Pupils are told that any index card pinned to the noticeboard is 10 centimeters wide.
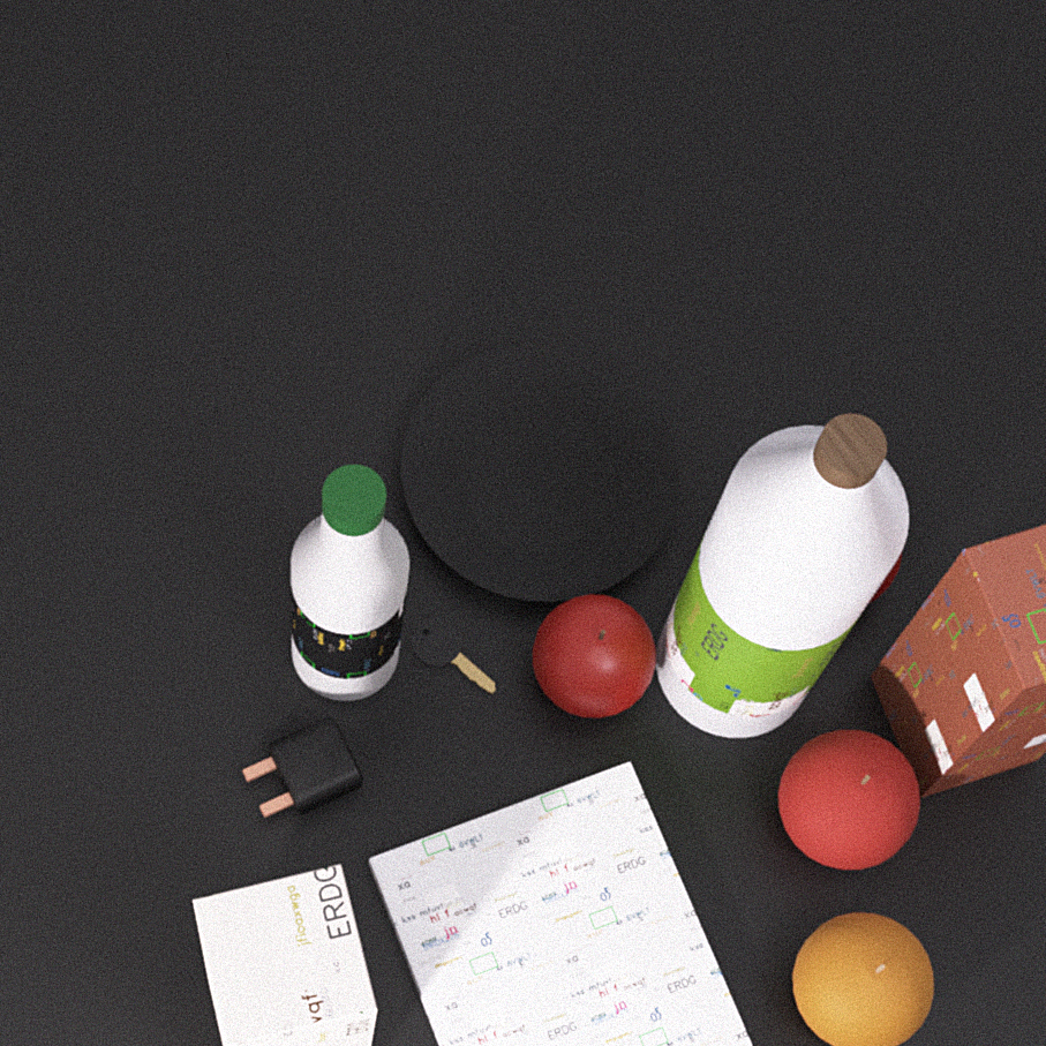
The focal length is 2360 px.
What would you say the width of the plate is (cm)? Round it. Around 16 centimeters across.
